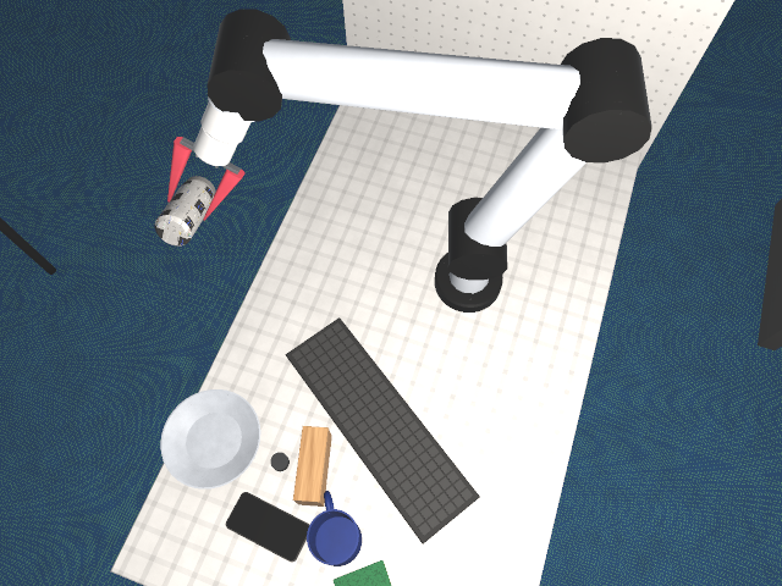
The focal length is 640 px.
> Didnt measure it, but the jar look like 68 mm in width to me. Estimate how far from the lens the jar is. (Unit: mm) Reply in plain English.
1055 mm.
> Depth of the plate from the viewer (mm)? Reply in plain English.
Its depth is about 1189 mm.
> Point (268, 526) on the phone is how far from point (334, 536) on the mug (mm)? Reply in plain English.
117 mm
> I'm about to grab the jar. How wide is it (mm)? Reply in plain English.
57 mm wide.
